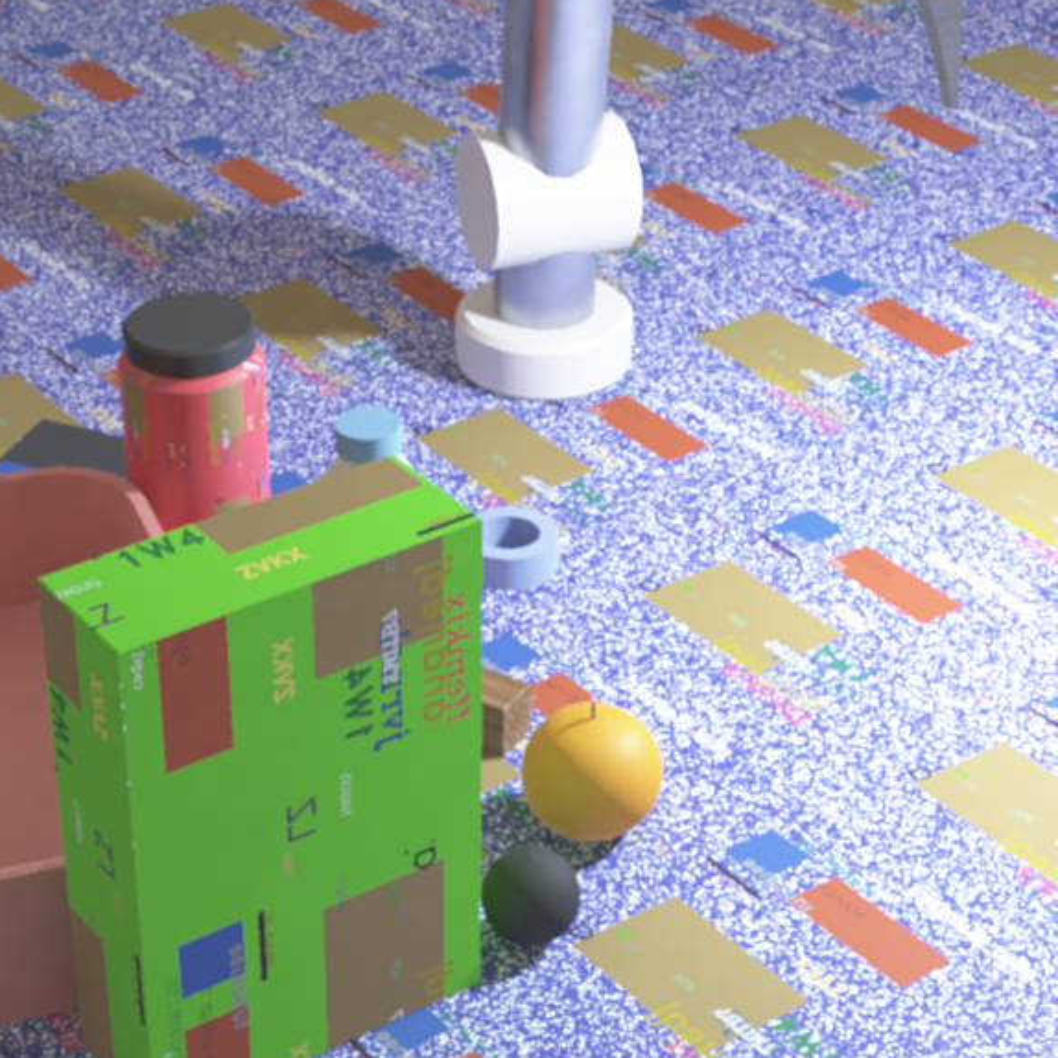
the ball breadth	4.1 centimeters
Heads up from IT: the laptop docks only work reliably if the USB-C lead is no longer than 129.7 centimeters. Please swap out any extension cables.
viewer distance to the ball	124 centimeters
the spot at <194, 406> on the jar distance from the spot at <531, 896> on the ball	31.6 centimeters
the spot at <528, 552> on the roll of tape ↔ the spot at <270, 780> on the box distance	40.5 centimeters
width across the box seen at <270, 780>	16.9 centimeters
